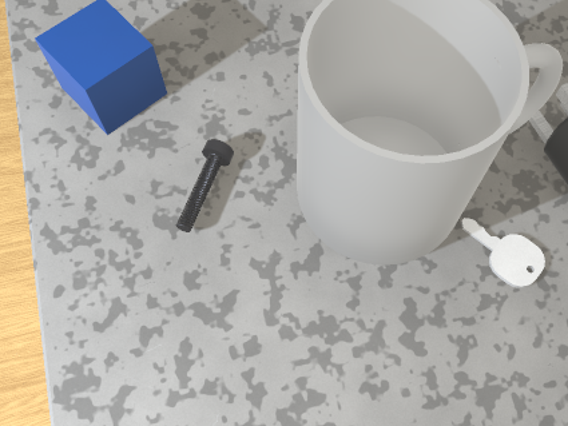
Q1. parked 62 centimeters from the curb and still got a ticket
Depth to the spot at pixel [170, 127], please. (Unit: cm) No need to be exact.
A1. 35 centimeters

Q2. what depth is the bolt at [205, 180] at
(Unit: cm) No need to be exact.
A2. 33 centimeters

